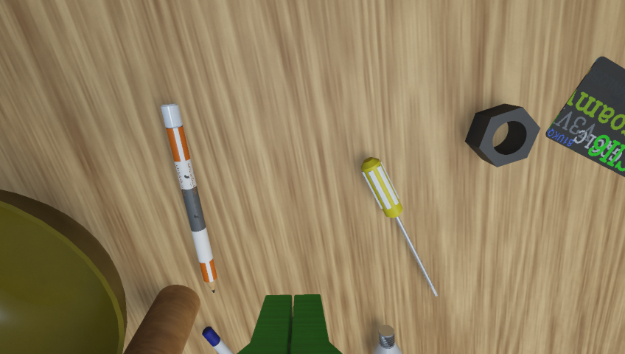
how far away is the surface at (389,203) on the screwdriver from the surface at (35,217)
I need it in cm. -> 18.9 centimeters
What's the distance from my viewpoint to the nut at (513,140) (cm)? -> 19.7 centimeters
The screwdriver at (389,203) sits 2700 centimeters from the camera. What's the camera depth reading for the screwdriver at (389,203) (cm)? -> I think there's been a mix-up: it looks like 20.1 centimeters, not 2700 centimeters.
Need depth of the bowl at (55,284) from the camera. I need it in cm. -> 21.8 centimeters
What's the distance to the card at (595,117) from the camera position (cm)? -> 20.2 centimeters
